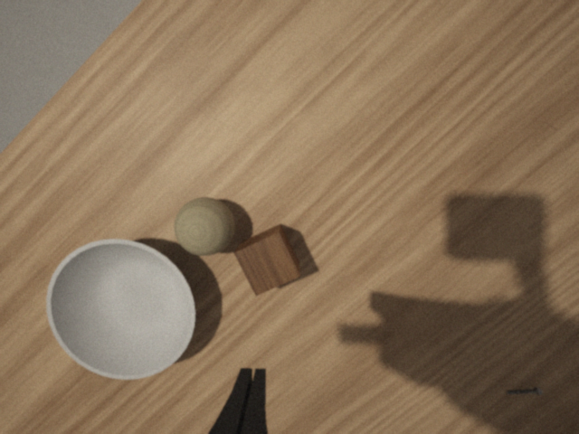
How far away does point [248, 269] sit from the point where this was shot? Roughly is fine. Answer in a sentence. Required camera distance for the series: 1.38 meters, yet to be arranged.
The camera is separated from point [248, 269] by 0.21 meters.

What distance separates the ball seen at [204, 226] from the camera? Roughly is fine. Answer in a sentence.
The ball seen at [204, 226] is at a depth of 0.2 meters.

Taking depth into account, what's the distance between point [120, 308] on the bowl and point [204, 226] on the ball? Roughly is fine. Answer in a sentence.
The 3D distance between point [120, 308] on the bowl and point [204, 226] on the ball comes to 0.11 meters.

